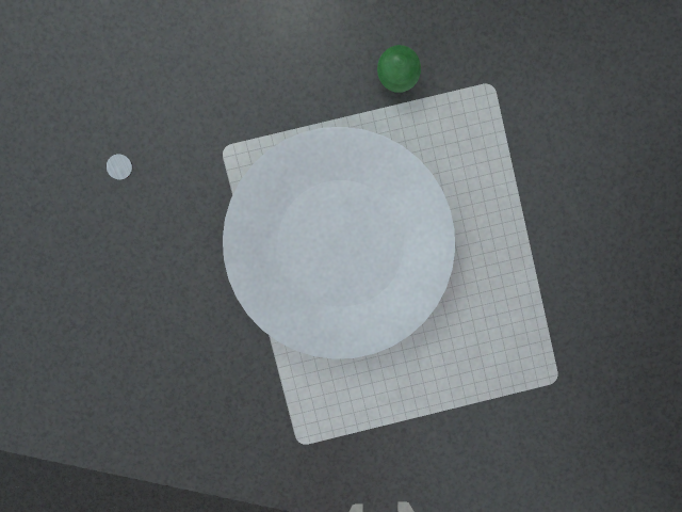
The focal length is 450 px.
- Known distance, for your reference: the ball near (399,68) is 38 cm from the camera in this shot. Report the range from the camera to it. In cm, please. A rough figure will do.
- 38 cm
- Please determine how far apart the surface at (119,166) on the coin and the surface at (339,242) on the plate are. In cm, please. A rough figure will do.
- 22 cm
